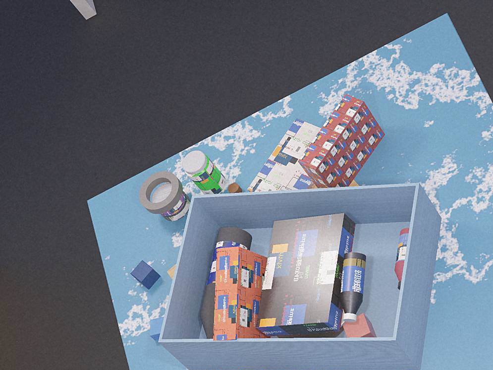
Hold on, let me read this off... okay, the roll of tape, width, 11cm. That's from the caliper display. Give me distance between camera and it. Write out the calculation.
Real size ≈ 11.0 cm (as stated)
Endpoints: (145, 207), (176, 177)
Size in the image = √((176 - 145)² + (207 - 177)²) = 43 px
Focal length ≈ 1450 px
Depth = focal length · real size / size in the image = 1450 · 11.0 / 43 = 370.9 cm
